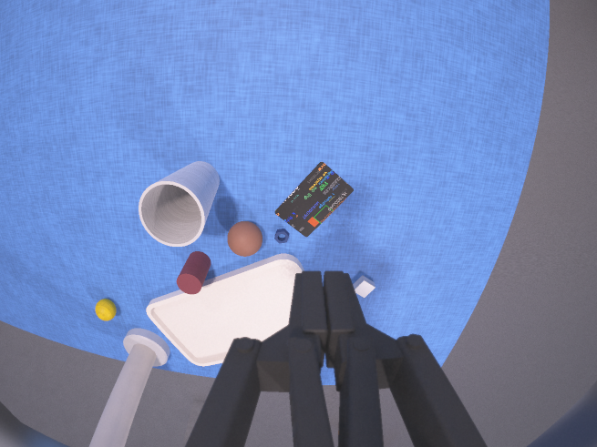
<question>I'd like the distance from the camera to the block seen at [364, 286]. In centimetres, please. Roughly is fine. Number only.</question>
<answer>40</answer>
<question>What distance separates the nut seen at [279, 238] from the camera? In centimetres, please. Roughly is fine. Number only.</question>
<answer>38</answer>
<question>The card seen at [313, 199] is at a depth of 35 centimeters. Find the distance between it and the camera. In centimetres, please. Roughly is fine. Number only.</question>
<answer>35</answer>
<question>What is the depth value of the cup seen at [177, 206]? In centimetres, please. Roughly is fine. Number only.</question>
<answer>31</answer>
